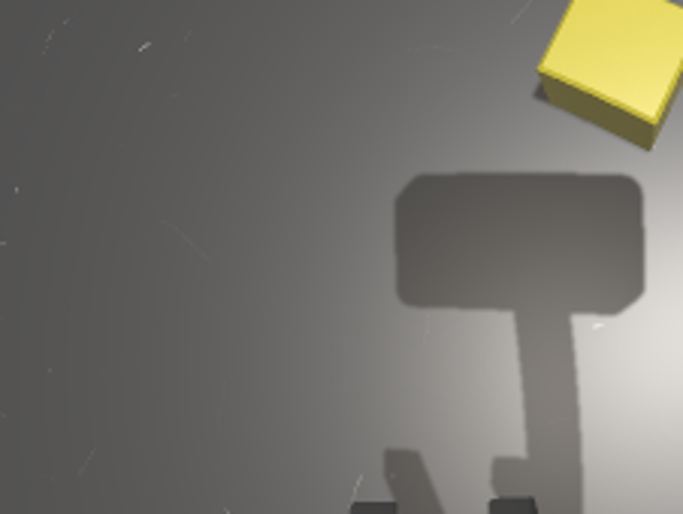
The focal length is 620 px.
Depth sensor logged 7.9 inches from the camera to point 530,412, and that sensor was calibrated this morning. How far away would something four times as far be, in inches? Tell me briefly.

It works out to 31.6 inches.

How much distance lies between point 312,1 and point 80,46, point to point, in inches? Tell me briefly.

Straight line: 5.6 inches.

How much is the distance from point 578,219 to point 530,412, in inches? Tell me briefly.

2.7 inches

